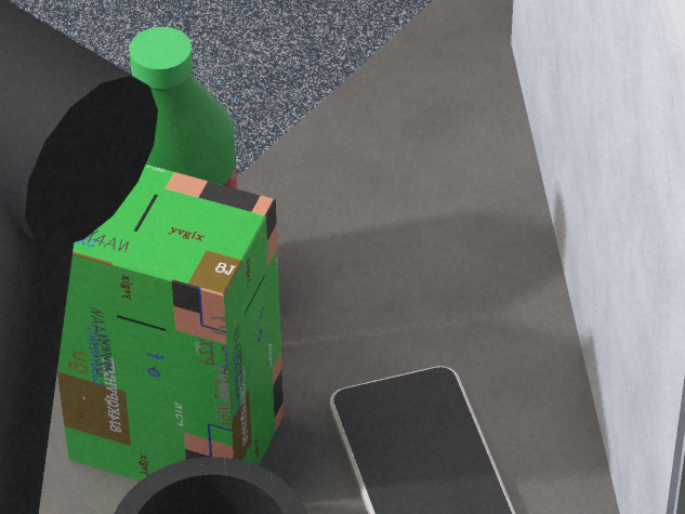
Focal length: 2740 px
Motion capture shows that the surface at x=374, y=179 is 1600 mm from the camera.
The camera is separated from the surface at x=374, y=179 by 1600 mm.
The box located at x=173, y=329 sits 1345 mm from the camera.
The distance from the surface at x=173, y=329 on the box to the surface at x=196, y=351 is 16 mm.
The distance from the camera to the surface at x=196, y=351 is 1351 mm.
